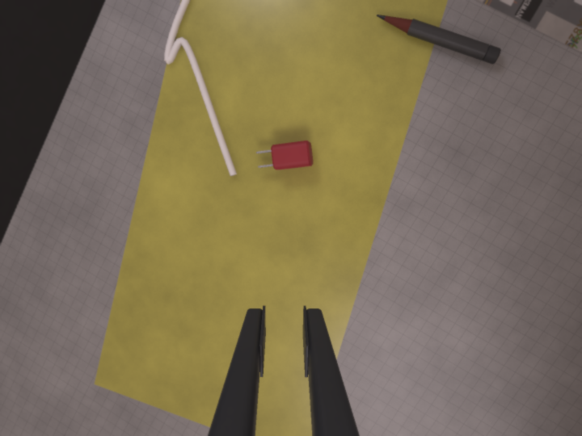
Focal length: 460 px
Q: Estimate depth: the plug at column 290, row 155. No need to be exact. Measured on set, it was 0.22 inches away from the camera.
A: It looks closer to 16 inches, so I'd double-check that 0.22 inches.
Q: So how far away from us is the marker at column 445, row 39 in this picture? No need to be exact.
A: Roughly 15 inches
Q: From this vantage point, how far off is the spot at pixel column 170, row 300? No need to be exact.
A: Roughly 18 inches
